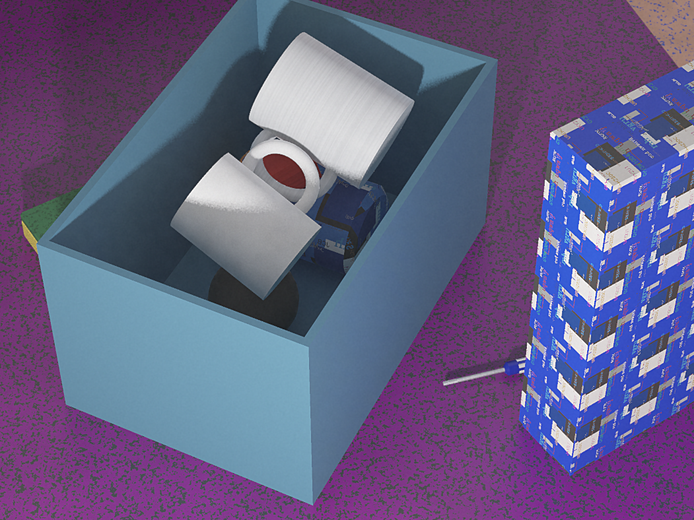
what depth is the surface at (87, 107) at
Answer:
1.536 m.
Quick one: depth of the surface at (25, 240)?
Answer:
1.433 m.
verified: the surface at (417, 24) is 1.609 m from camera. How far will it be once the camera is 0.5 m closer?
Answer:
1.109 m.
